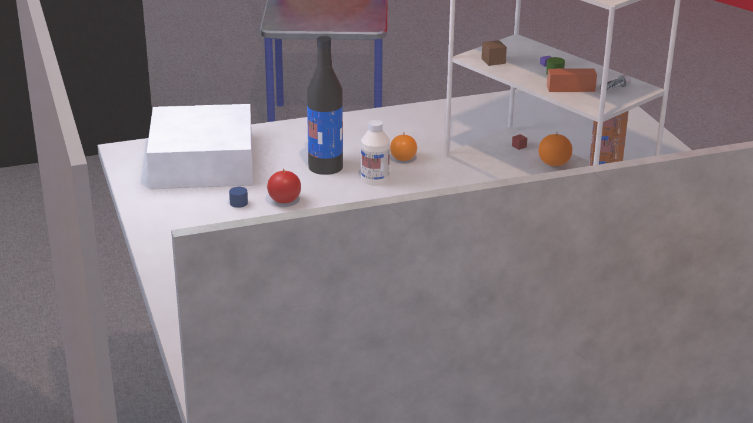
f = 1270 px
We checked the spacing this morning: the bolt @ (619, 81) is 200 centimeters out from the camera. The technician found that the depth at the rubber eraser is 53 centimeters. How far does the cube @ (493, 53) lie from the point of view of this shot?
208 centimeters
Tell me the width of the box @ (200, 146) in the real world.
17 centimeters
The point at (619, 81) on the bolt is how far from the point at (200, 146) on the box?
68 centimeters
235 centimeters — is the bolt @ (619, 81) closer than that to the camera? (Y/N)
Y
